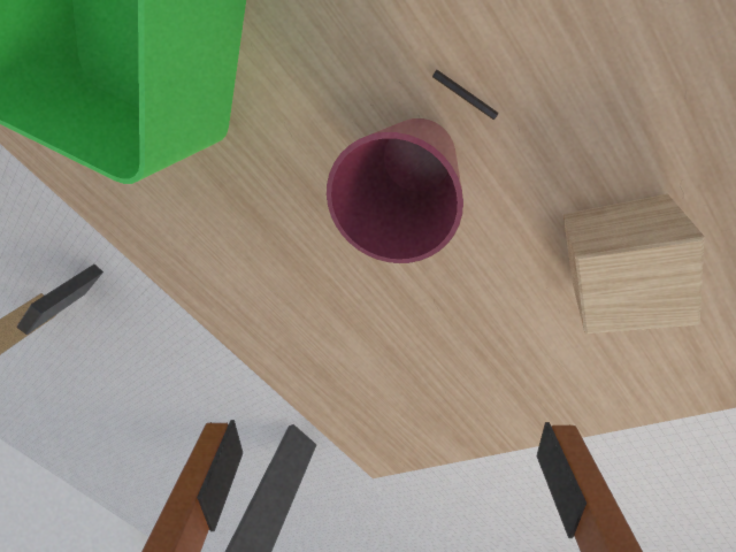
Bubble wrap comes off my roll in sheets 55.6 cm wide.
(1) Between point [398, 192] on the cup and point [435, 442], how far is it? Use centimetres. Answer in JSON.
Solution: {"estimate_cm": 31}
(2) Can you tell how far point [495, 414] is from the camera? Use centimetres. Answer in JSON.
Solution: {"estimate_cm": 39.6}
